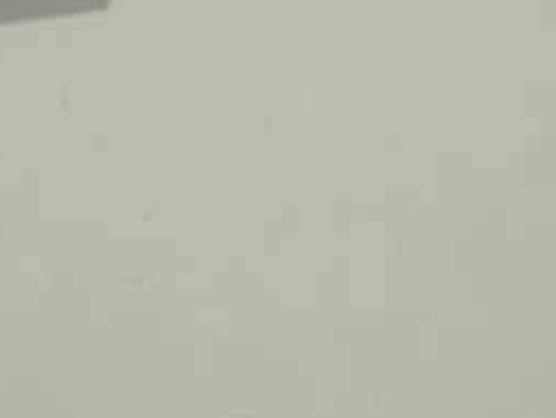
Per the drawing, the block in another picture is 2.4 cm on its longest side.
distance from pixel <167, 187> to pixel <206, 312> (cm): 4.8
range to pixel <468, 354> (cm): 44
